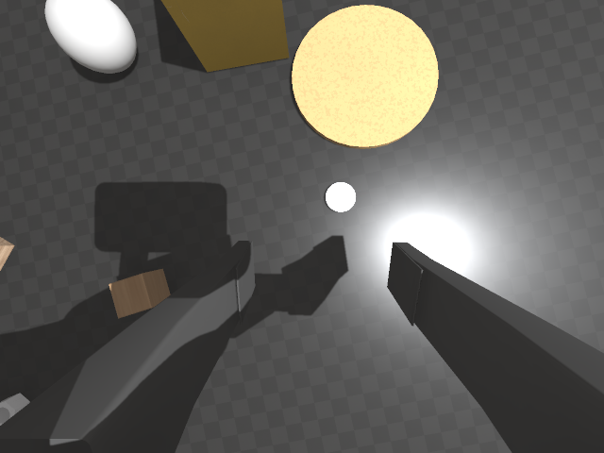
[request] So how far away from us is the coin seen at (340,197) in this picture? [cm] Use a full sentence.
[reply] The camera sees the coin seen at (340,197) at a depth of 16 centimetres.
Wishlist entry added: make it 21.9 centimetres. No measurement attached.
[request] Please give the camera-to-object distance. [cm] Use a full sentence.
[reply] The range from the camera to the coin seen at (340,197) is 16 centimetres.
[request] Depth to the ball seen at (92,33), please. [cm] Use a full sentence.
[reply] Relative to the camera, the ball seen at (92,33) sits at a depth of 13.6 centimetres.
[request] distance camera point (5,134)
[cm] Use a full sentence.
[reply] Point (5,134) sits 17.3 centimetres from the camera.
